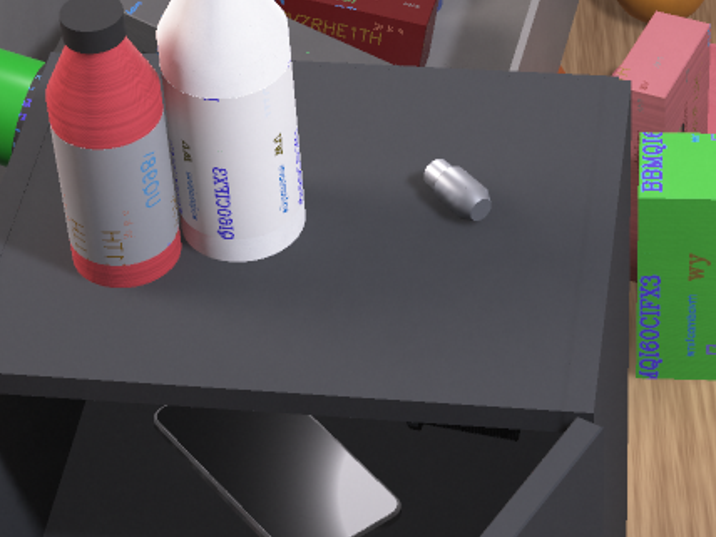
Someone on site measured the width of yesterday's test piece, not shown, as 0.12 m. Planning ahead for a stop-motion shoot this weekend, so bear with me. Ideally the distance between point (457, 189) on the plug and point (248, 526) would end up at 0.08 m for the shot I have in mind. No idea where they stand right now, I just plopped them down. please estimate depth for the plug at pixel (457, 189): Depth: 1.34 m.
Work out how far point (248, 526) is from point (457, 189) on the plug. Approximately 0.24 m.
